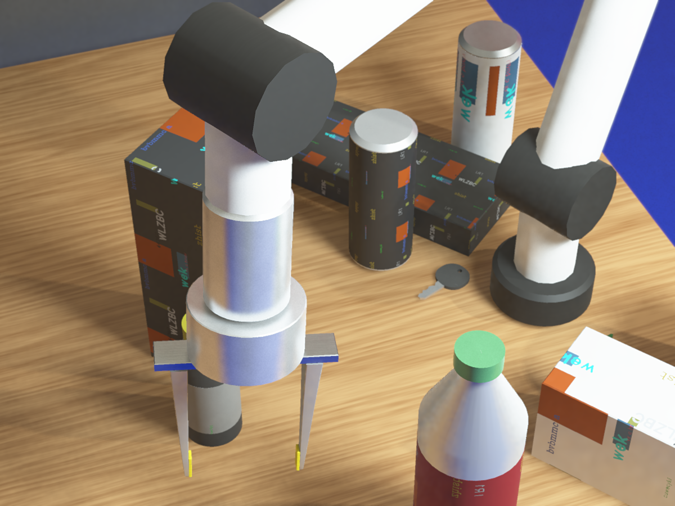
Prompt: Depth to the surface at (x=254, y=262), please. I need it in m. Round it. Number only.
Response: 0.79

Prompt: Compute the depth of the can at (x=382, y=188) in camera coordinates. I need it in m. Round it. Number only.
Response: 1.1

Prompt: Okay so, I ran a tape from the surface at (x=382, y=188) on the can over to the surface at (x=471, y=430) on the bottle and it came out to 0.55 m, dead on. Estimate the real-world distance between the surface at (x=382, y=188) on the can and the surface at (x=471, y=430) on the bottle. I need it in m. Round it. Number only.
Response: 0.55

